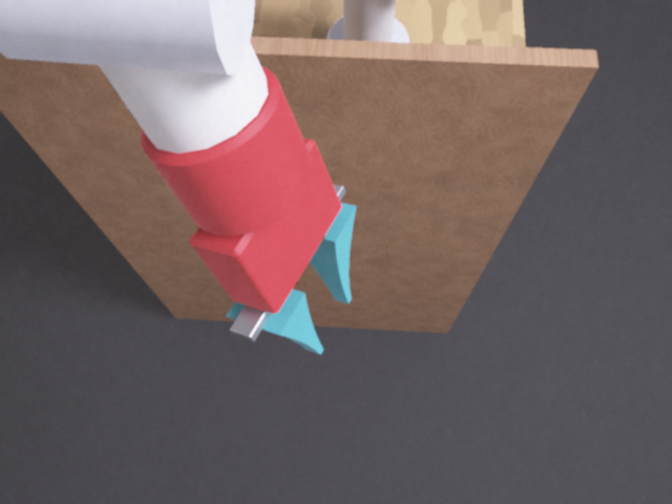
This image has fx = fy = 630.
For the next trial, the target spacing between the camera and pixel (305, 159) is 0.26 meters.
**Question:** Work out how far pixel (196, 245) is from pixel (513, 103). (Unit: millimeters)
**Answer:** ~428 millimeters

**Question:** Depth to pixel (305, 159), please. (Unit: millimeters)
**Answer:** ~303 millimeters

